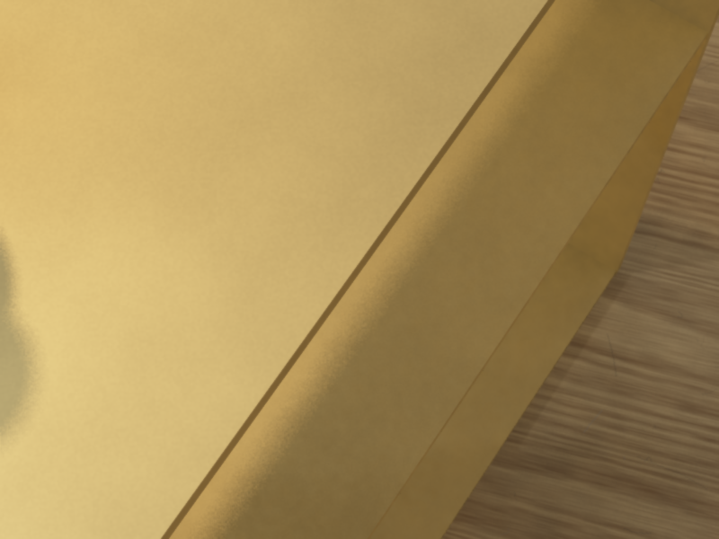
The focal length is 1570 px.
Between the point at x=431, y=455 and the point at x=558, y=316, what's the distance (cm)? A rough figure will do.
10cm

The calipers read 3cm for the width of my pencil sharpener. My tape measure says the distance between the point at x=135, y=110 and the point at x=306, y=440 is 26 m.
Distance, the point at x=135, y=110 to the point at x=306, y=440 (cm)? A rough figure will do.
Roughly 26cm. The 26 m figure must have the wrong number or unit.

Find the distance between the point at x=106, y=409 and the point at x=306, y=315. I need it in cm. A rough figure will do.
4cm

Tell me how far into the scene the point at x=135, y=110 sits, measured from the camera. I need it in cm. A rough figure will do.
31cm

